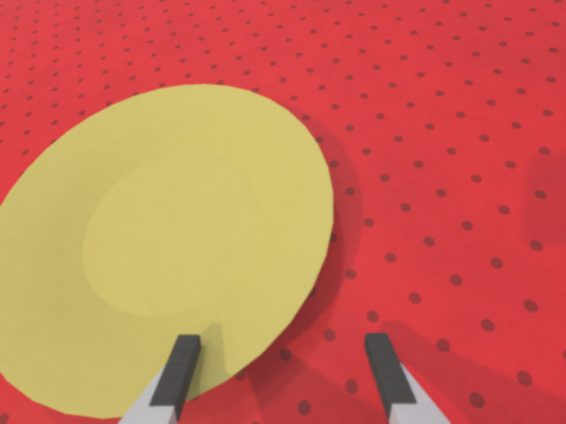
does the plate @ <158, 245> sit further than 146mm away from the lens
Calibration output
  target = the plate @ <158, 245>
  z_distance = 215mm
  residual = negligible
Yep

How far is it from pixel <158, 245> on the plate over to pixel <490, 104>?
279mm

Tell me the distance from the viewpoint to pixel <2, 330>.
175mm

